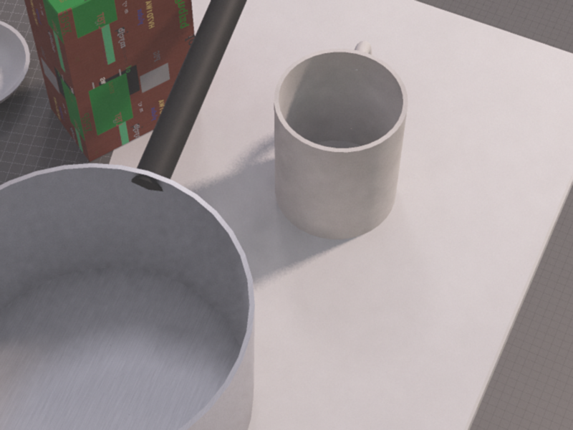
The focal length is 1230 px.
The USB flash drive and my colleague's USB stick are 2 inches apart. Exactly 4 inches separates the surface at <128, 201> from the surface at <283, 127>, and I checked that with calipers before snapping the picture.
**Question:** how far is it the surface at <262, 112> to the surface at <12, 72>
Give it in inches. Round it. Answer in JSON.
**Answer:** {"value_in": 7}

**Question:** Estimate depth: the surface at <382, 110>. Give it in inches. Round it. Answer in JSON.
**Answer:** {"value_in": 31}

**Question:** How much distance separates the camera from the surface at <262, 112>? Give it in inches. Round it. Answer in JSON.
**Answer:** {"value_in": 34}

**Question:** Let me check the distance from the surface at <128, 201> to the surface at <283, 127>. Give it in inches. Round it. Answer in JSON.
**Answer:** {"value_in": 4}

